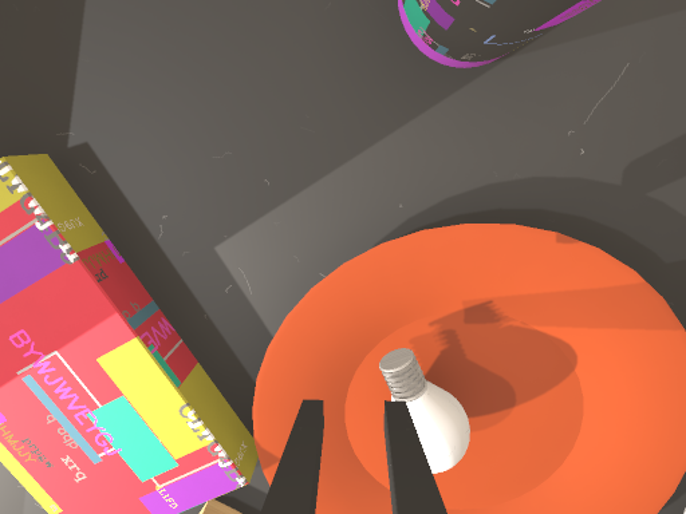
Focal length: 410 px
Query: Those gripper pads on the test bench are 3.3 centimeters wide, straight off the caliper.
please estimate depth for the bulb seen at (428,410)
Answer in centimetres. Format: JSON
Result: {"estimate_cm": 17.7}
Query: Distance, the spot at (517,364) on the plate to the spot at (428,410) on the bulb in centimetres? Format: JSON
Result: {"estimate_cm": 5.5}
